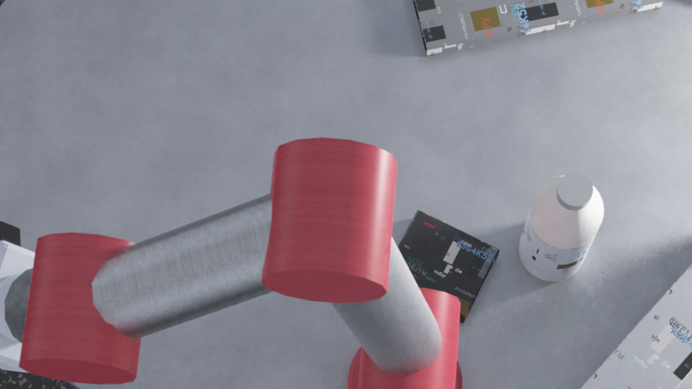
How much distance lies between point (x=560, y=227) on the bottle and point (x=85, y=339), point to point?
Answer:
That's roughly 514 mm.
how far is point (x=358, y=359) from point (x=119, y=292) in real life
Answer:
Around 478 mm.
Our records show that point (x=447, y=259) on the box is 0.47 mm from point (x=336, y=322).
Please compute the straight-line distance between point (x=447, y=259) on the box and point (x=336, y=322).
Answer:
About 119 mm, going by the photo. Is 0.47 mm a typo?
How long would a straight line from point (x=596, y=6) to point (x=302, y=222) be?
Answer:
About 710 mm apart.
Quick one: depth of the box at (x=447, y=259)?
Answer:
About 1600 mm from the camera.
